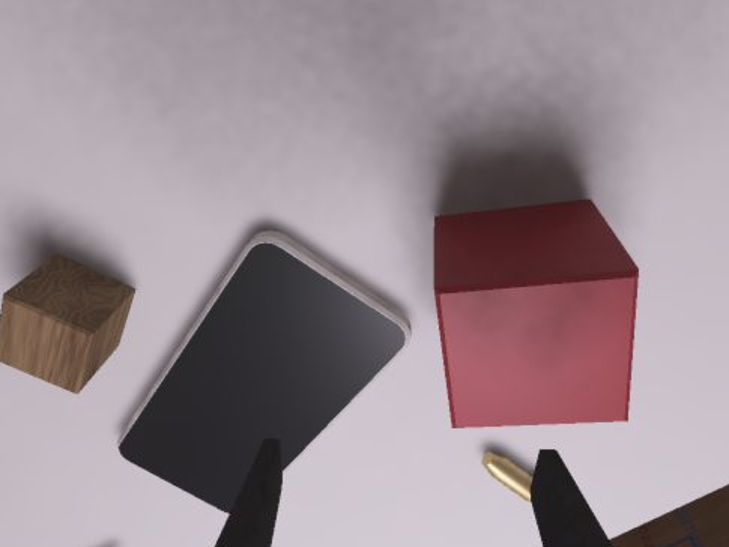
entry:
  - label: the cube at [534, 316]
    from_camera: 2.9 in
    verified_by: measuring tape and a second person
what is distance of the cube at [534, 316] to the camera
2.9 in

